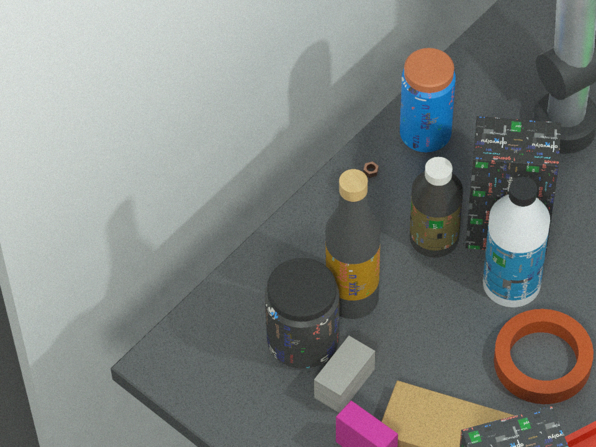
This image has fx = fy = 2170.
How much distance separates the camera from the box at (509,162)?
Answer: Depth: 2.36 m.
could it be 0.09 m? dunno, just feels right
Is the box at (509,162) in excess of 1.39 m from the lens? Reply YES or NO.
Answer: YES
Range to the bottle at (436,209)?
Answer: Close to 2.42 m.
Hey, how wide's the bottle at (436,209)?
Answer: About 0.06 m.
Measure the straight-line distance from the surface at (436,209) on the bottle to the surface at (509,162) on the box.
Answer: Around 0.11 m.
